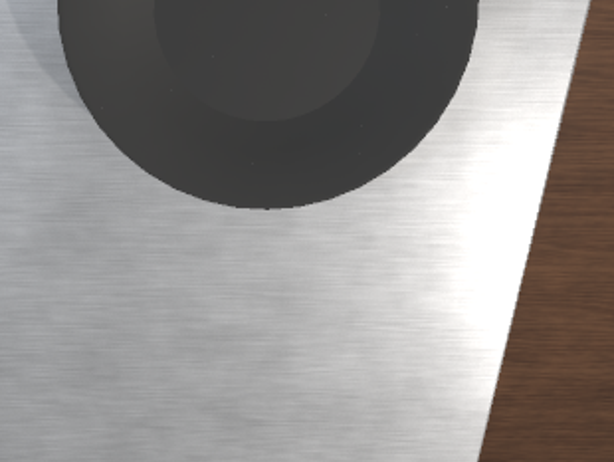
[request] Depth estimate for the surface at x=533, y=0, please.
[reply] Roughly 34.9 centimetres.
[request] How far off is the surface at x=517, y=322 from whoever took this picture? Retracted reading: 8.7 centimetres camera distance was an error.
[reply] Maybe 154.2 centimetres.
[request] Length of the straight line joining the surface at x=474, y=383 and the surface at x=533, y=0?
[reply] It's about 24.4 centimetres.
